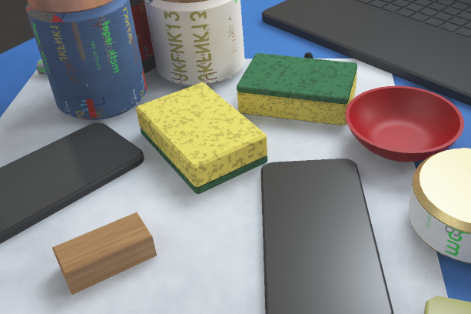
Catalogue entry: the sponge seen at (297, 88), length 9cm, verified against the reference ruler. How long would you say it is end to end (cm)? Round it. 9cm
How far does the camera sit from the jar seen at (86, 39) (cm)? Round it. 40cm
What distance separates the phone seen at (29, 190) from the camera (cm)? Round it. 37cm
